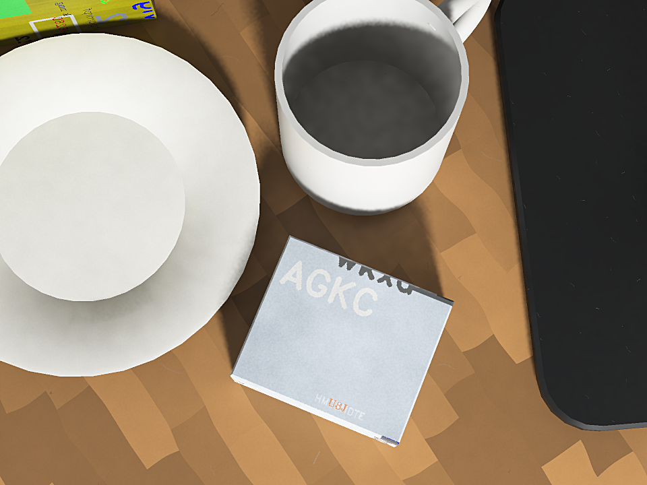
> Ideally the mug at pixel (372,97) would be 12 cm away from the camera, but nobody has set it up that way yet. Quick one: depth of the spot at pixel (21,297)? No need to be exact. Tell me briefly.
52 cm, roughly.
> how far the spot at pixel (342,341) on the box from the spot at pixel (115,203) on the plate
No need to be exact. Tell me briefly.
Somewhere around 13 cm.
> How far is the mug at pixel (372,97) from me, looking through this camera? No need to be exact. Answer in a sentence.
That's 55 cm.
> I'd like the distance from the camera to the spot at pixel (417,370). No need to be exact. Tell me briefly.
49 cm or so.
